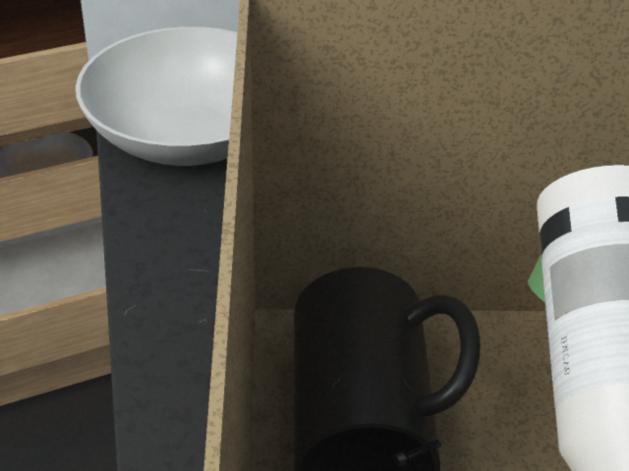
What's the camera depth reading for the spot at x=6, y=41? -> Seen from the camera, the spot at x=6, y=41 lies at a depth of 173.6 cm.
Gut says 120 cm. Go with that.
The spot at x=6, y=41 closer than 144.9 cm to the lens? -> no
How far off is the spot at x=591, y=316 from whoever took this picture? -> The distance from the camera to the spot at x=591, y=316 is 43.6 cm.
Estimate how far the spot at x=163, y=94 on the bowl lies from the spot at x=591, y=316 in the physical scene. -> Going straight from the spot at x=163, y=94 on the bowl to the spot at x=591, y=316 covers 49 cm.
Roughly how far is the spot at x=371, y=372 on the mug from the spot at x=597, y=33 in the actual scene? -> A straight line from the spot at x=371, y=372 on the mug to the spot at x=597, y=33 would be 20.5 cm long.
